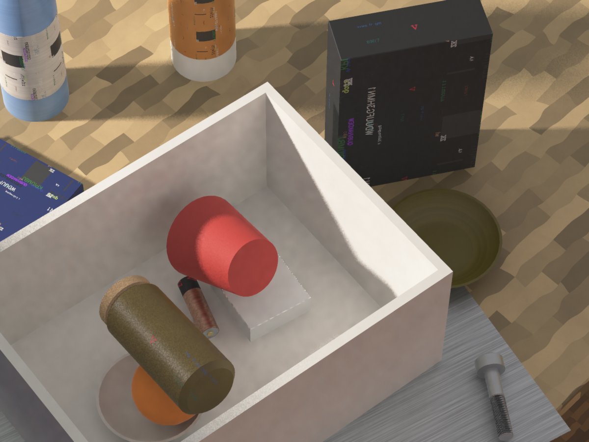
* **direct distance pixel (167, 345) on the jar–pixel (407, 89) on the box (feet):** 1.3
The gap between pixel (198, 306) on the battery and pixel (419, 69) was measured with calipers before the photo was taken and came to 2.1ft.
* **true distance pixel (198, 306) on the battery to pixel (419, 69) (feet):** 2.1
